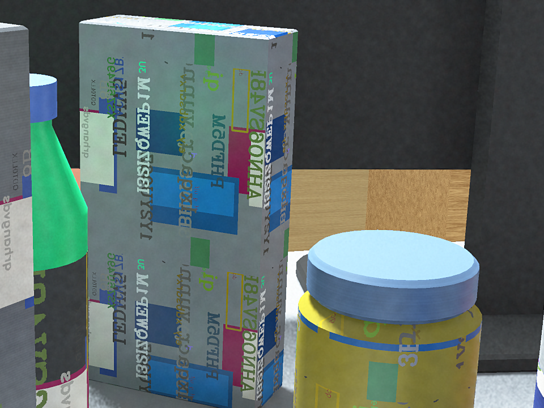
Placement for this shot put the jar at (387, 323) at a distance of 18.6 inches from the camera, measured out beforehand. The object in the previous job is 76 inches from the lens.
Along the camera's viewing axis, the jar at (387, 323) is 18.6 inches out.
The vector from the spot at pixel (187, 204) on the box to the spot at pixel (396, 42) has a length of 8.7 inches.
